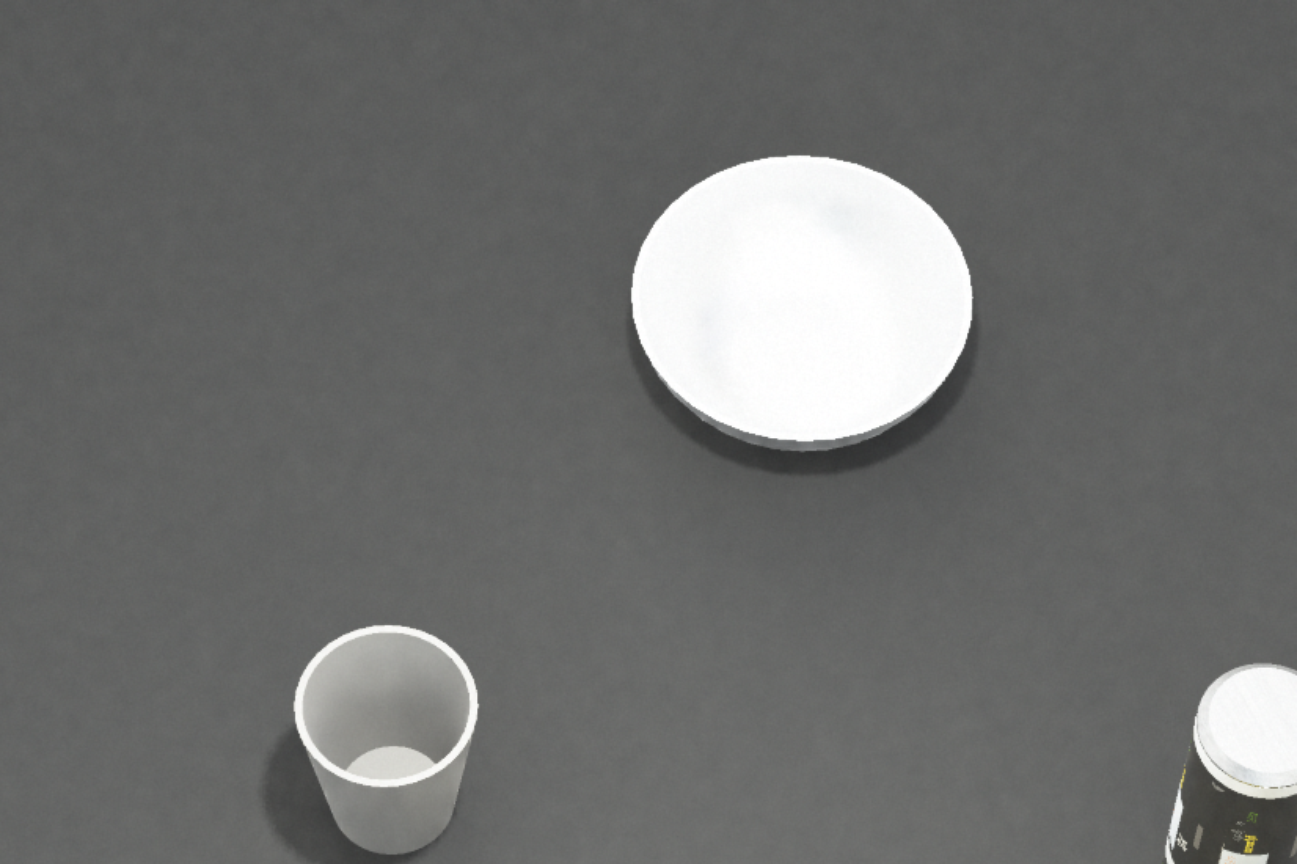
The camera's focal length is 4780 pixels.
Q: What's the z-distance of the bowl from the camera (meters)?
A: roughly 2.05 m
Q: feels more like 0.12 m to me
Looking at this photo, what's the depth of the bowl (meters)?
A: roughly 2.05 m
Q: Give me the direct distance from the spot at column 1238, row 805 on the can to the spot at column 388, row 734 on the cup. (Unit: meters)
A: roughly 0.35 m
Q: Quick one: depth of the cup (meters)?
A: roughly 1.94 m
